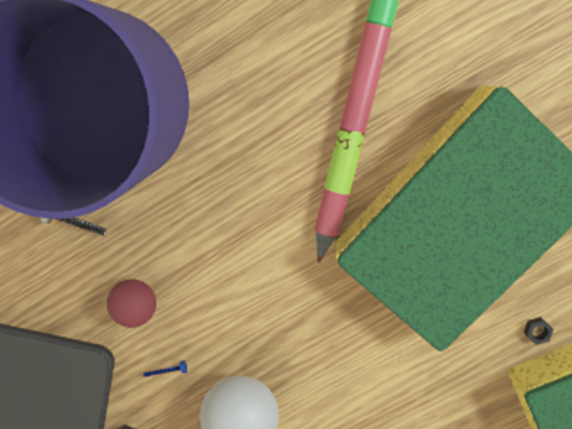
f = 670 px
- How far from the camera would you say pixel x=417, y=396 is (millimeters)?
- 375 mm
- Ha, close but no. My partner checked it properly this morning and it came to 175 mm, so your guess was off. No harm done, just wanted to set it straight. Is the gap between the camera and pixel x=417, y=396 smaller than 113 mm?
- nope
